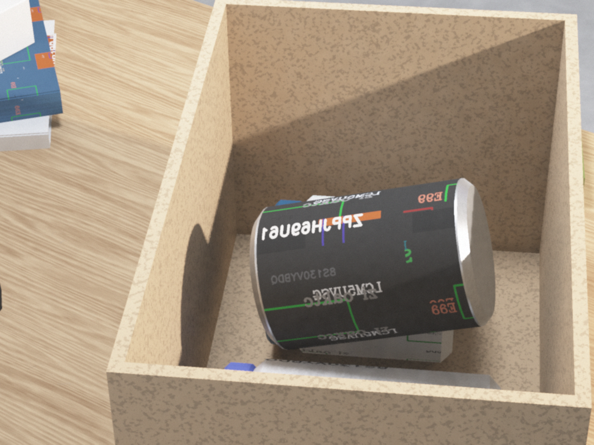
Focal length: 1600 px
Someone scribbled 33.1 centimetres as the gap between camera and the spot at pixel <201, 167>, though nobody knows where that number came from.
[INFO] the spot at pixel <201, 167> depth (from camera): 84.2 centimetres.
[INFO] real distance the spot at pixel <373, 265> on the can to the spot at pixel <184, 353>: 12 centimetres.
